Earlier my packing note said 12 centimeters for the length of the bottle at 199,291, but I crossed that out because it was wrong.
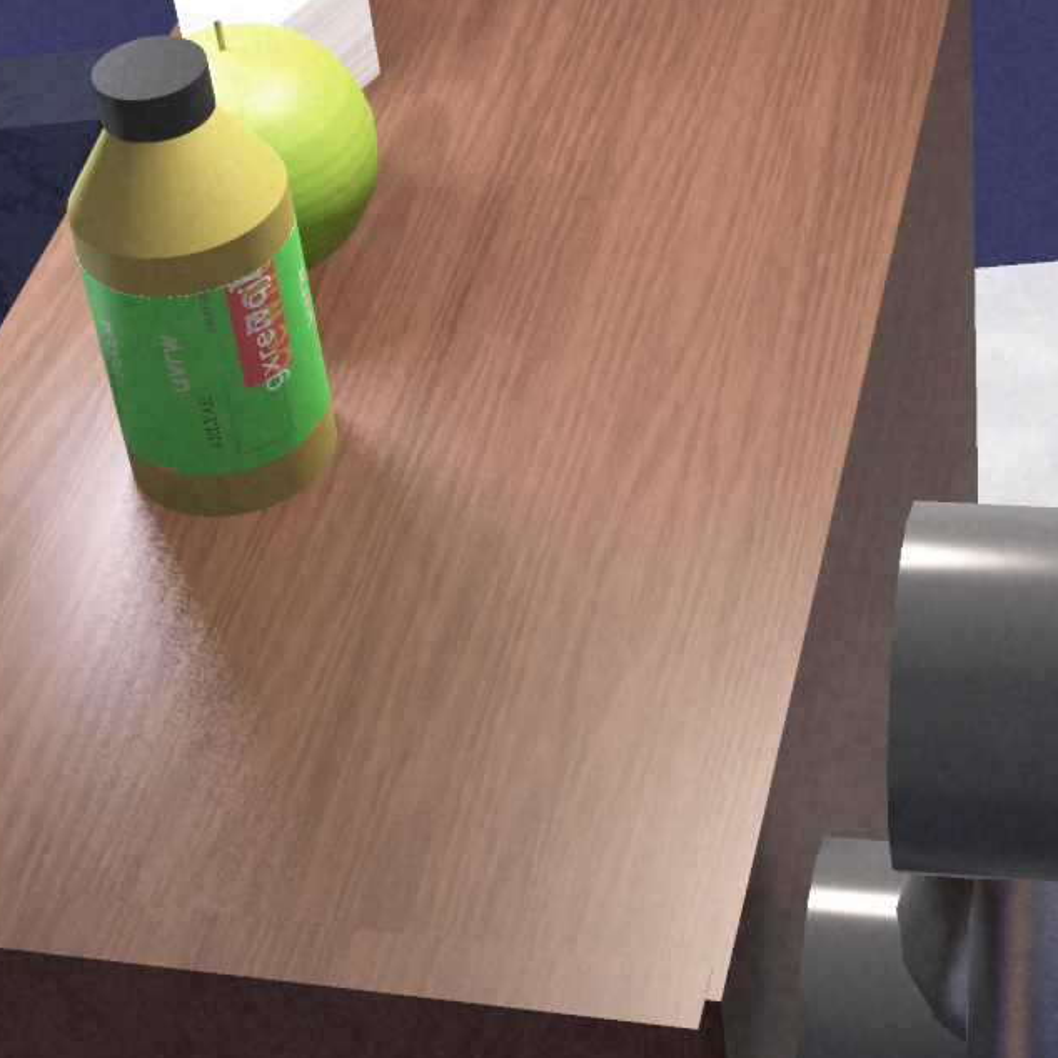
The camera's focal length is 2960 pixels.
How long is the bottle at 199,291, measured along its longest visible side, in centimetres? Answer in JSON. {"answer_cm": 13.3}
